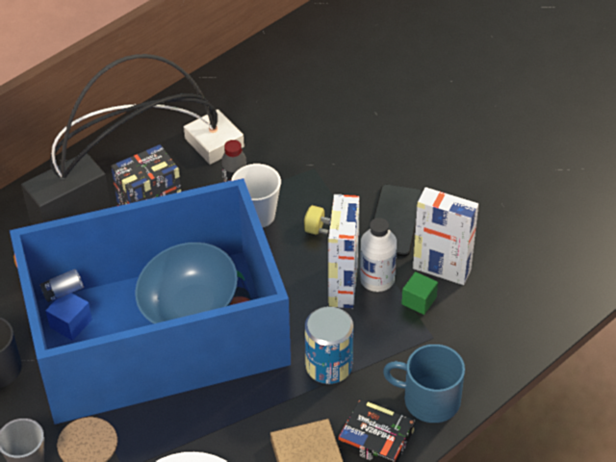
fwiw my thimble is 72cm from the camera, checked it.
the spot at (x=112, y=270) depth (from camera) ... 235cm
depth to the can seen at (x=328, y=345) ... 216cm
